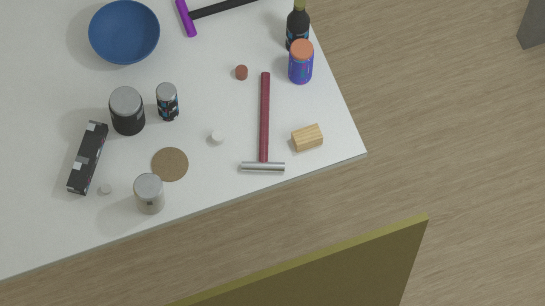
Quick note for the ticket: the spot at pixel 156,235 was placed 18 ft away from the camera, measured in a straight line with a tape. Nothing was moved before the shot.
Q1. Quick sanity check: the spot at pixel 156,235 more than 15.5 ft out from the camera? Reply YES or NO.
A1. YES.

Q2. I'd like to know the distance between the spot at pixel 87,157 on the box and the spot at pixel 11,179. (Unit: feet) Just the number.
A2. 0.8

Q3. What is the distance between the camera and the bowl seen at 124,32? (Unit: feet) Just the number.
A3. 15

